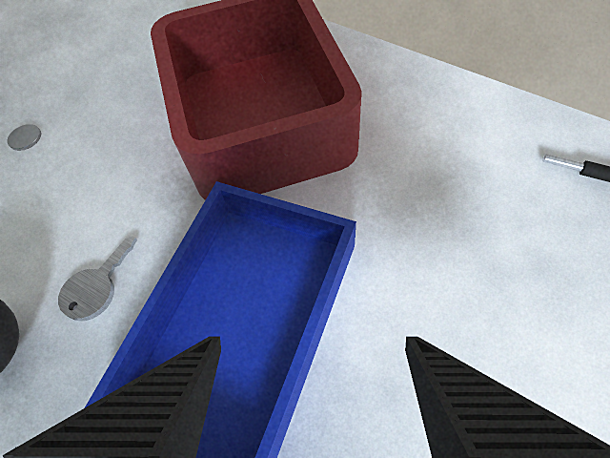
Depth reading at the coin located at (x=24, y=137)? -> 24.5 cm
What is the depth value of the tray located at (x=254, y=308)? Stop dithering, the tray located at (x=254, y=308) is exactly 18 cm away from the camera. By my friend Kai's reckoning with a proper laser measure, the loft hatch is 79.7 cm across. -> 18 cm
